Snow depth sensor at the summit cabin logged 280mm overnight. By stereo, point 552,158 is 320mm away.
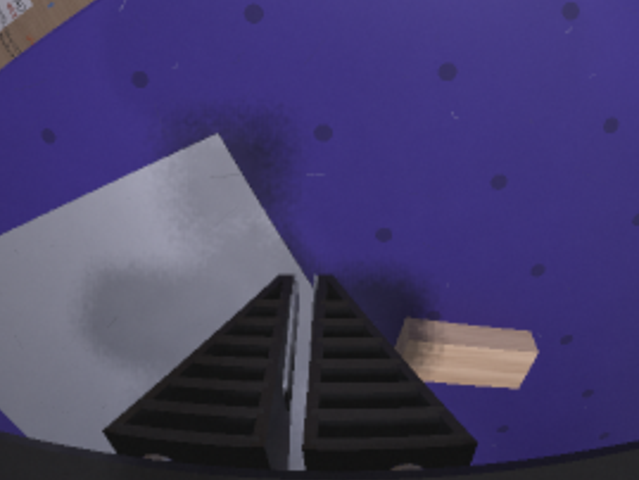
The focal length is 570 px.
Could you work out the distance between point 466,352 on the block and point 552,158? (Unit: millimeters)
143mm.
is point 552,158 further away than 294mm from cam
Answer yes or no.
Yes.
